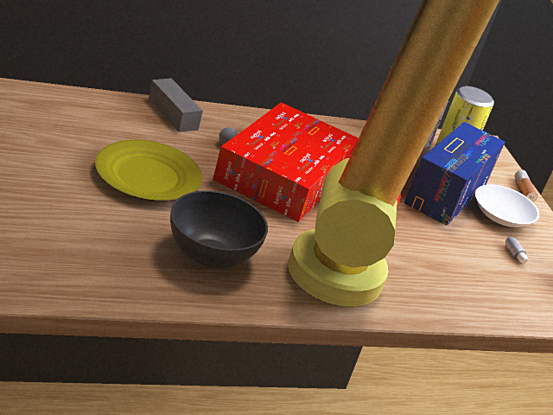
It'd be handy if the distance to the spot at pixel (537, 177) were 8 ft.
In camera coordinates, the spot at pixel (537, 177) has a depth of 10 ft.
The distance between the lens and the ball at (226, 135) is 4.7 ft.
